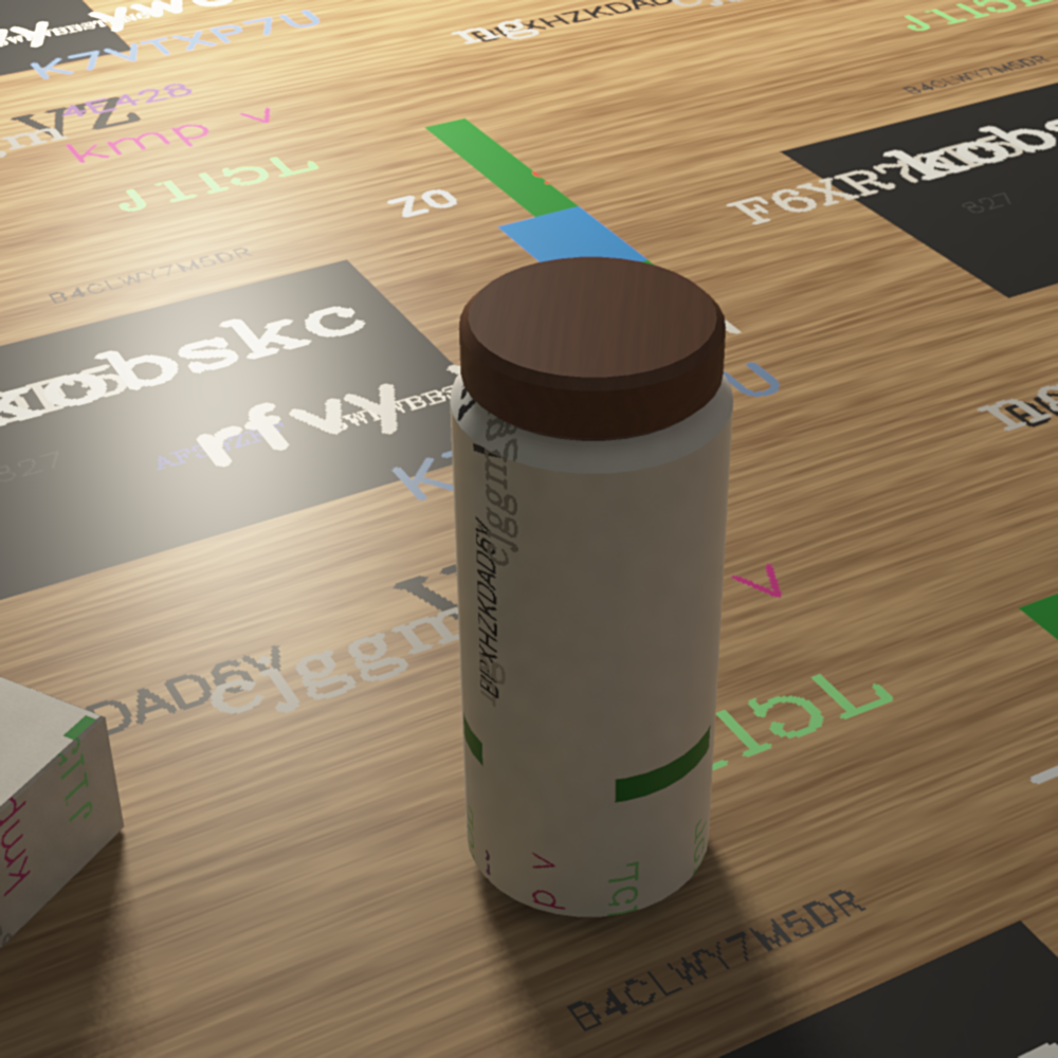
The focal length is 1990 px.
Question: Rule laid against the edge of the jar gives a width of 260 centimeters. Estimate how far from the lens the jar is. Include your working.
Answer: 260 centimeters can't be right, so I'll go by the picture.
True size ≈ 5.9 cm
Endpoints: (457, 586), (722, 586)
Size in the image = 722 − 457 = 265 px
Depth = focal length × true size ÷ size in the image = 1990 × 5.9 ÷ 265 = 44.3 cm
